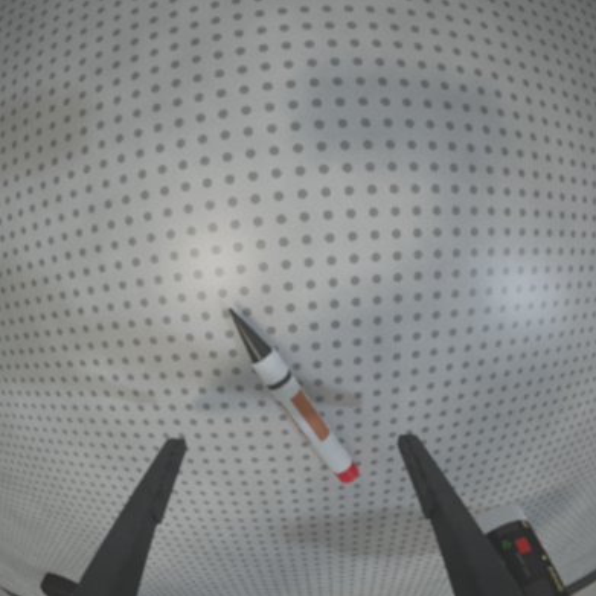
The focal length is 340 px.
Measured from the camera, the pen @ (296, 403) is 13 cm away.
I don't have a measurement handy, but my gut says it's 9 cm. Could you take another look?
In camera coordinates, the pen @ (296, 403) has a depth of 13 cm.
